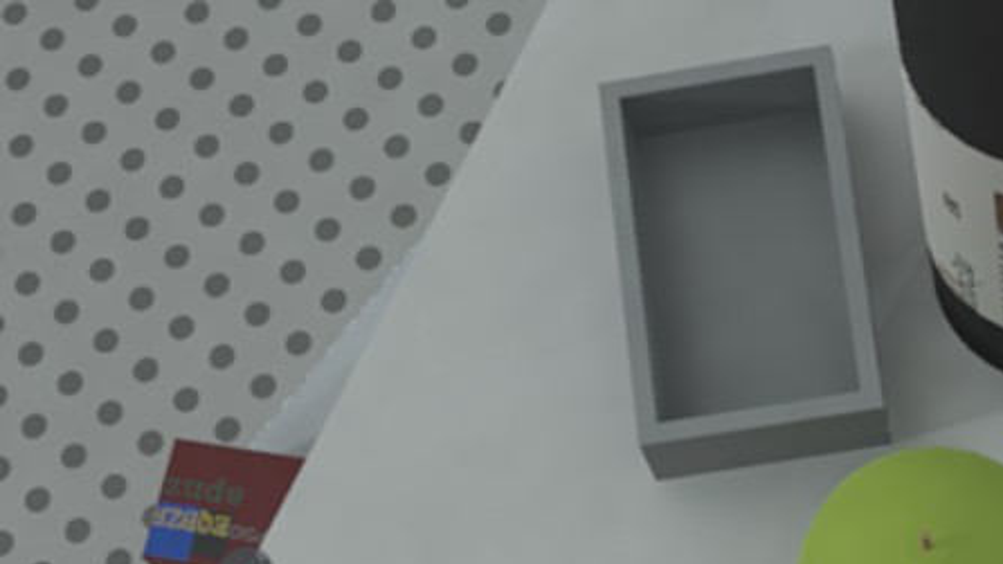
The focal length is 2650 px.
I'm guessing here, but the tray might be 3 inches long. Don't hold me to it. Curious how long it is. 5 inches
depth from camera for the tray 34 inches
